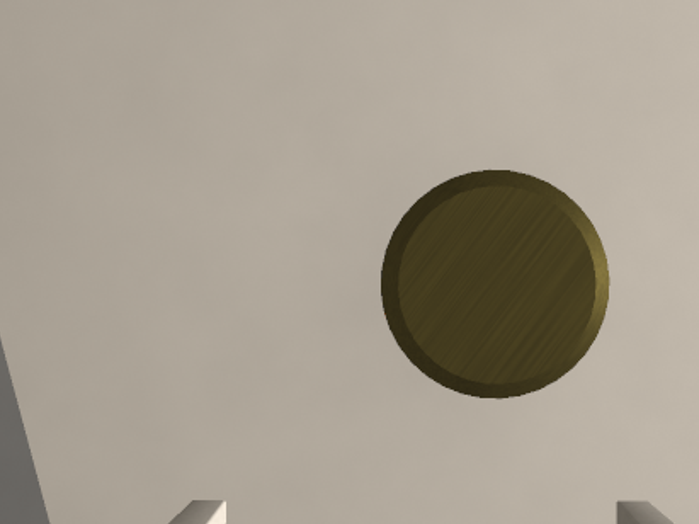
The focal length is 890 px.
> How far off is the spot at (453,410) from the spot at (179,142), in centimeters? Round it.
About 14 cm
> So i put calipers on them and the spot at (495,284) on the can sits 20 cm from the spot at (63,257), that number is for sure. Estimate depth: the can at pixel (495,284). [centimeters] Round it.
About 20 cm
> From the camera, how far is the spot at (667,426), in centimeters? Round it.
About 33 cm
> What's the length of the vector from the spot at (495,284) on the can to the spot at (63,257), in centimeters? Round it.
20 cm
